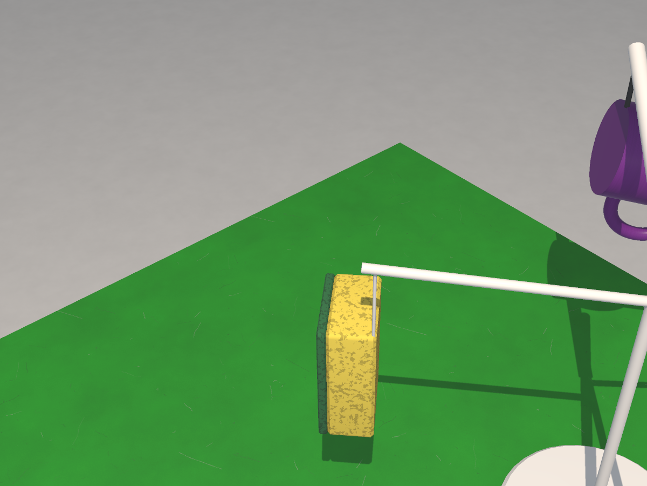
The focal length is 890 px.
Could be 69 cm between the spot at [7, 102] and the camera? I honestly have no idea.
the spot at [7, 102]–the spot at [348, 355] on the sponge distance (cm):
237
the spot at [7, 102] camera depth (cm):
267
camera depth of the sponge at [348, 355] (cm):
56
